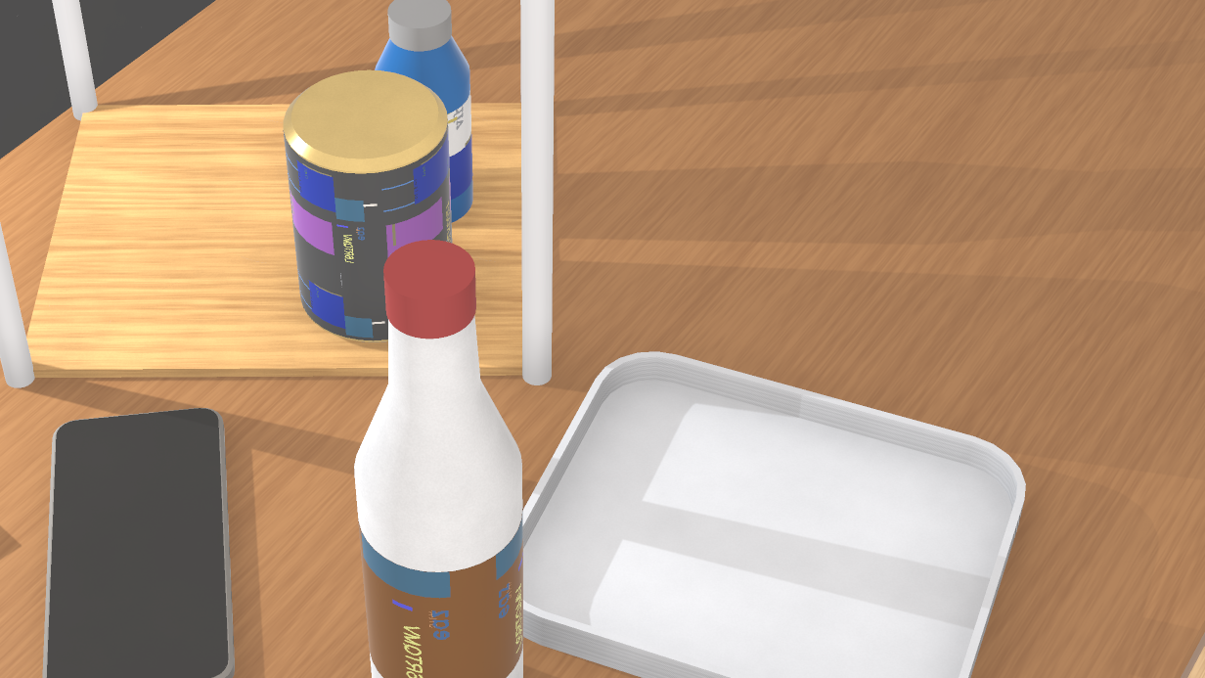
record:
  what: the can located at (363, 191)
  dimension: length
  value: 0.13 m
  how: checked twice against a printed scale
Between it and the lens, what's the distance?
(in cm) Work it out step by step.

True size = 13.0 cm (your figure)
Edge pixels: (364, 70), (373, 341)
Size in pixels = sqrt((373 - 364)**2 + (341 - 70)**2) = 271 px
Focal length ~ 2080 px
Distance from the camera = focal length * true size / size in pixels = 2080 * 13.0 / 271 = 99.8 cm
